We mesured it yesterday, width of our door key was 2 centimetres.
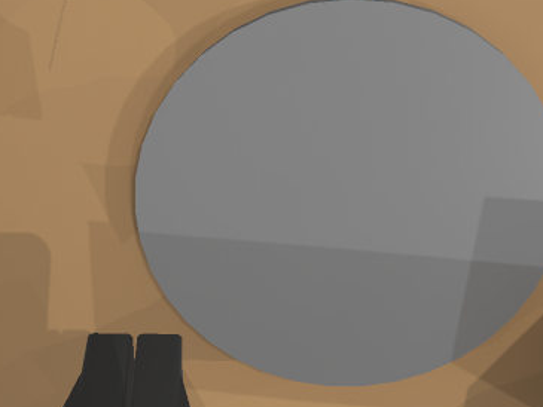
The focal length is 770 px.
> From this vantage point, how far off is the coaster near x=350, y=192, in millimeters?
188 millimeters
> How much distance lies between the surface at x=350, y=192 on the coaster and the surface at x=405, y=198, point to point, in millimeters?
13 millimeters
